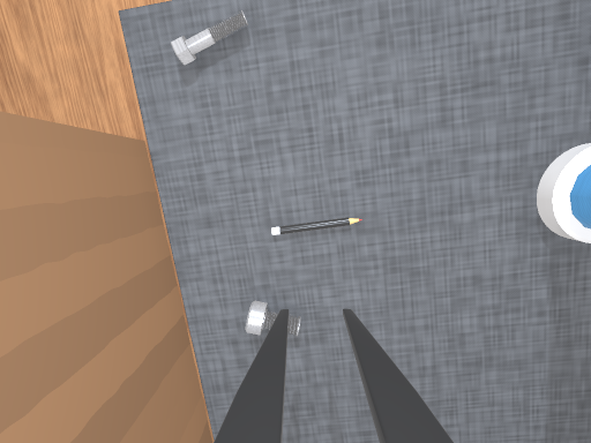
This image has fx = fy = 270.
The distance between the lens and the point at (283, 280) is 282 mm.
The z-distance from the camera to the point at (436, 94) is 245 mm.
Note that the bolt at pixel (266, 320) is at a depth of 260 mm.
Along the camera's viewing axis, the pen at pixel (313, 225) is 258 mm out.
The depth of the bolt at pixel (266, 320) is 260 mm.
